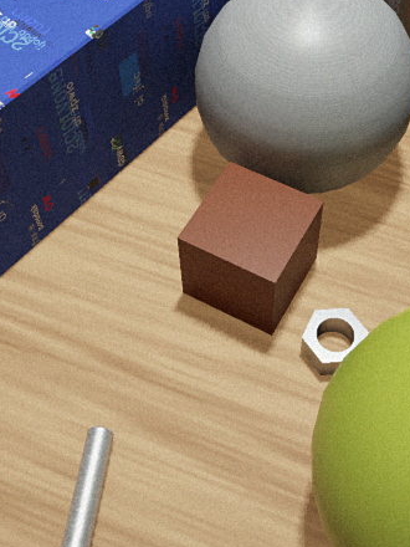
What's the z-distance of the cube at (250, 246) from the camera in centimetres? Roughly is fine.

24 cm

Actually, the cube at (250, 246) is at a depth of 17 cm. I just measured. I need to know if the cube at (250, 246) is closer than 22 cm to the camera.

Yes

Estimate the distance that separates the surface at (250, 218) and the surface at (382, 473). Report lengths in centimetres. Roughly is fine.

6 cm

